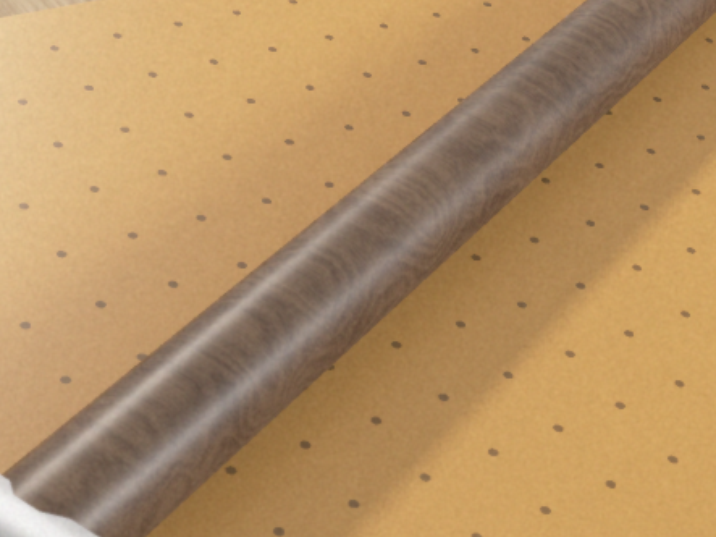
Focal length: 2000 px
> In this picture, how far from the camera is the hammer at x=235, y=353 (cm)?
Around 38 cm
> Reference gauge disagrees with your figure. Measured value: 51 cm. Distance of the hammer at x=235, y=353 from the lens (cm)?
51 cm
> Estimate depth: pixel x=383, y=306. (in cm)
Around 56 cm
